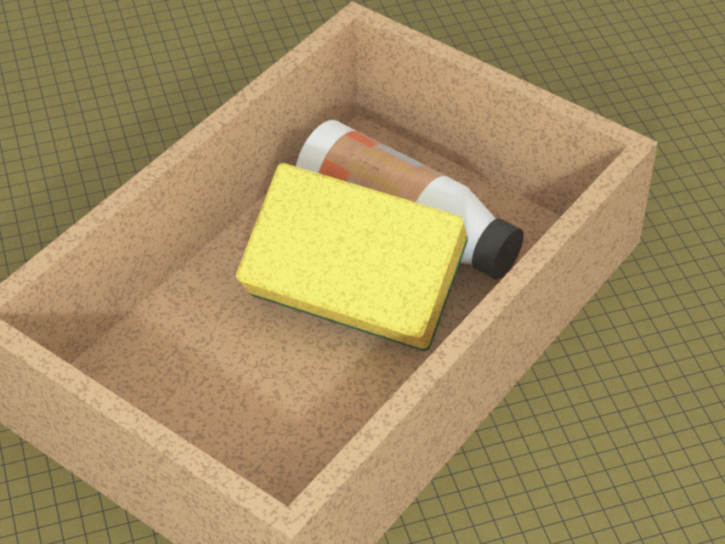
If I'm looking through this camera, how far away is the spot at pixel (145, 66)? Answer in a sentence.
The camera depth at the spot at pixel (145, 66) is 92.9 cm.
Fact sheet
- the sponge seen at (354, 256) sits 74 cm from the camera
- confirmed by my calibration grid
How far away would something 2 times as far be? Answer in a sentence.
It works out to 148 cm.
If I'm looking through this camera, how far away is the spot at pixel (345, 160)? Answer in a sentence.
The camera depth at the spot at pixel (345, 160) is 79.9 cm.
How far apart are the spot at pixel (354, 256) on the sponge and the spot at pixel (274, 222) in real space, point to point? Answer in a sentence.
In the real scene, the spot at pixel (354, 256) on the sponge and the spot at pixel (274, 222) are separated by 4.5 cm, point to point.
